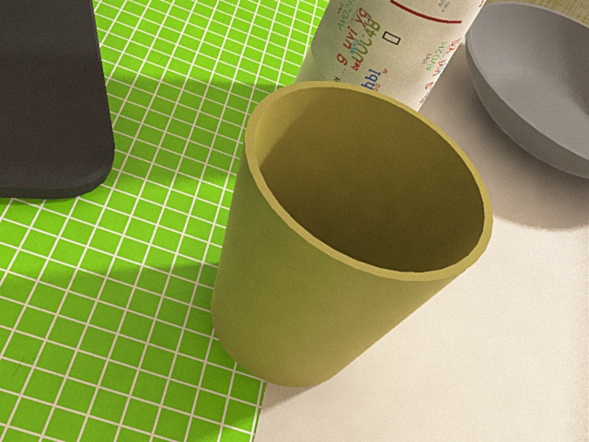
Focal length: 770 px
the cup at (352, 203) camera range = 29.2 cm
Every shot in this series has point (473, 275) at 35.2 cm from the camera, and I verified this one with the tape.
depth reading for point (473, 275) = 35.2 cm
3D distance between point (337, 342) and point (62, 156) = 13.4 cm
